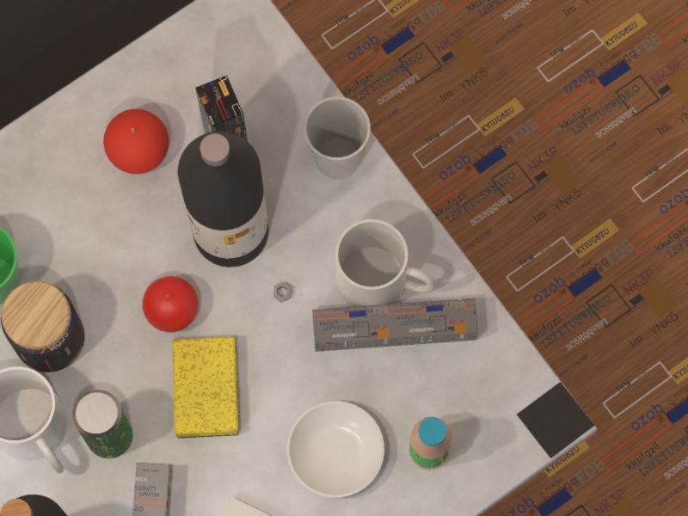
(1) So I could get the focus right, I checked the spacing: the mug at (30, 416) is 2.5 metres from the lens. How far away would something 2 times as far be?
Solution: 5 metres
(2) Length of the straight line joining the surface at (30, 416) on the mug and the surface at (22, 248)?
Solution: 0.2 metres
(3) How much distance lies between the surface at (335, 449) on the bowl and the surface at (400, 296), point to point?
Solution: 0.2 metres
